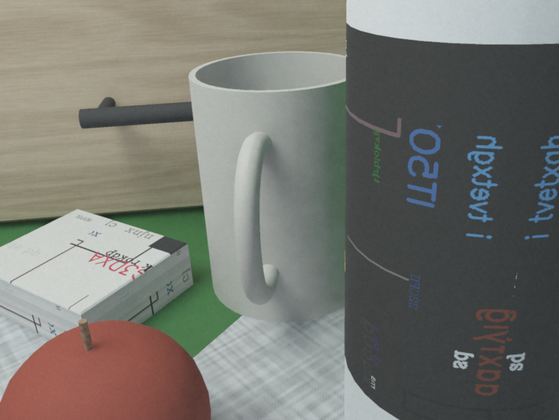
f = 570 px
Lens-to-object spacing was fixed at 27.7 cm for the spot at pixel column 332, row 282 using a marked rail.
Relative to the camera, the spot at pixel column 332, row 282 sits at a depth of 27.7 cm.
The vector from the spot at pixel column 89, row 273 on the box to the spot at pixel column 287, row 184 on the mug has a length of 10.8 cm.
